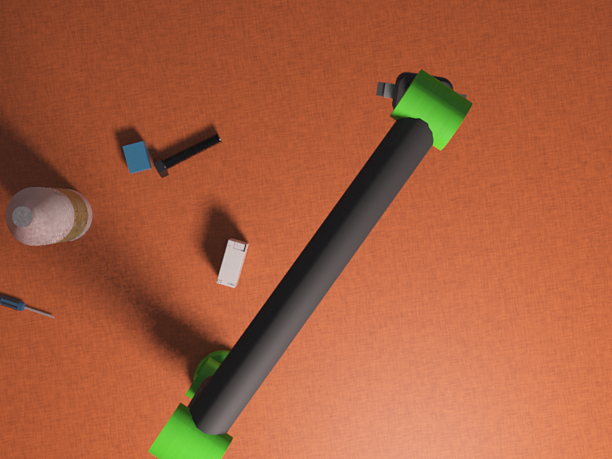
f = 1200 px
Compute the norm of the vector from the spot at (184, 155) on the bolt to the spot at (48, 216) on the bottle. 1 foot
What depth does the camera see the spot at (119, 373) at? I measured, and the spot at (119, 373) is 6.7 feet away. 6.7 feet
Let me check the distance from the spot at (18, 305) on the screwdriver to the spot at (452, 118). 2.9 feet
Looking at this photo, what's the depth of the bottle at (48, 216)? 5.8 feet
